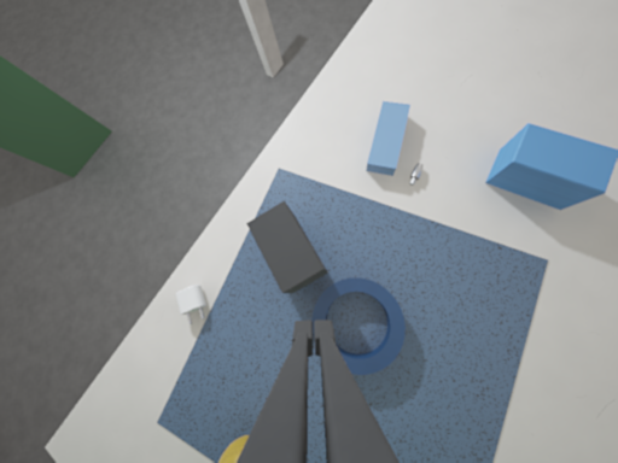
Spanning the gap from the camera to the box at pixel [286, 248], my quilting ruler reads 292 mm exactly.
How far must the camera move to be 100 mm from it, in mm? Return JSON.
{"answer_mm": 192}
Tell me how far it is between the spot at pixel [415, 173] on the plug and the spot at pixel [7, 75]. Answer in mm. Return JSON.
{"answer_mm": 1747}
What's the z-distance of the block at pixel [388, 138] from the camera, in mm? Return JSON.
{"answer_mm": 349}
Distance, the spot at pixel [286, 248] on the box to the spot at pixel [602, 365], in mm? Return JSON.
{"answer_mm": 370}
